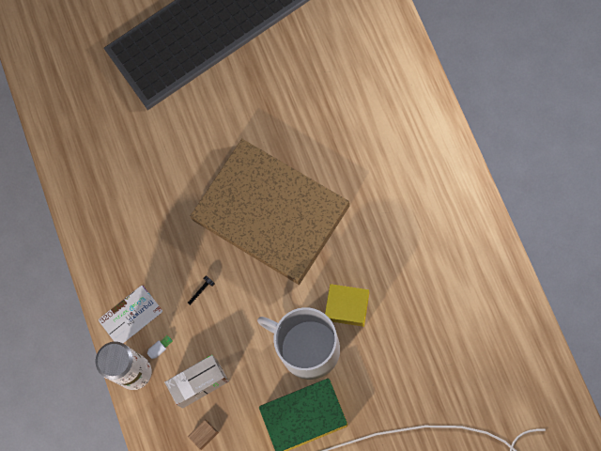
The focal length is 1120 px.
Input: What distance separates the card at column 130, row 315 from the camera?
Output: 5.6 ft
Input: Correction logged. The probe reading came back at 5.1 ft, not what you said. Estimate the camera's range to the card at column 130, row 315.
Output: 5.1 ft
